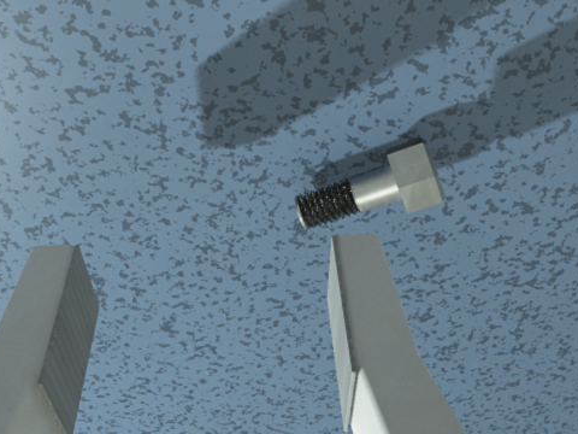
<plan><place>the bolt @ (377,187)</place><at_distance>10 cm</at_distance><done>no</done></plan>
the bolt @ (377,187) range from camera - 12 cm
